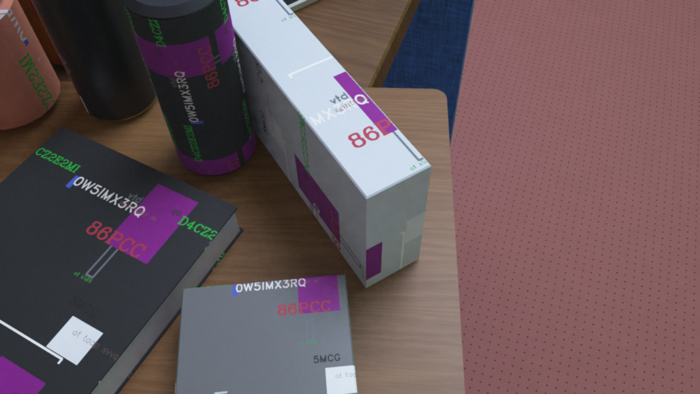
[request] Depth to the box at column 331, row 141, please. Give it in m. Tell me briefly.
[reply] 0.319 m from the camera.
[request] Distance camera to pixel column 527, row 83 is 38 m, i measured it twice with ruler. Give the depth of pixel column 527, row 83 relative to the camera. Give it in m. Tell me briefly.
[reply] Roughly 1.64 m. The 38 m figure must have the wrong number or unit.
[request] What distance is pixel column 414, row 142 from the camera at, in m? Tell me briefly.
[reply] The depth is 0.435 m.
